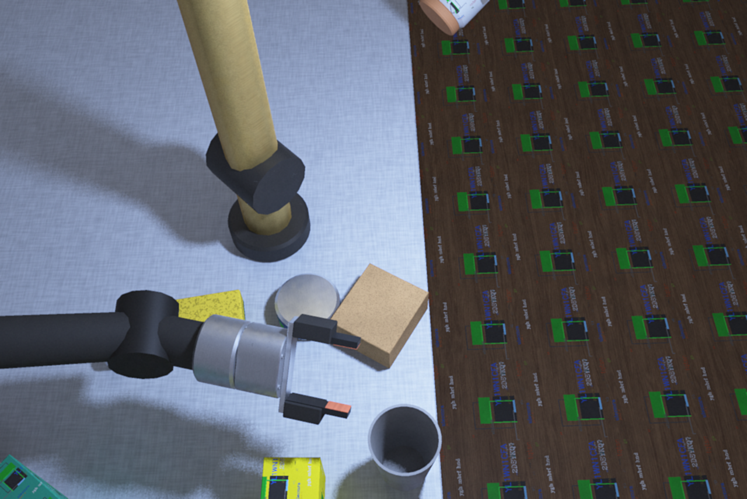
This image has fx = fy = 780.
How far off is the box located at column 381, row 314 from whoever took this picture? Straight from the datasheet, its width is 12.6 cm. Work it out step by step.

True size ≈ 12.6 cm (as stated)
Endpoints: (348, 293), (411, 333)
Size in the image = √((411 - 348)² + (333 - 293)²) = 75 px
Distance = focal length · true size / size in the image = 780 · 12.6 / 75 = 131.0 cm
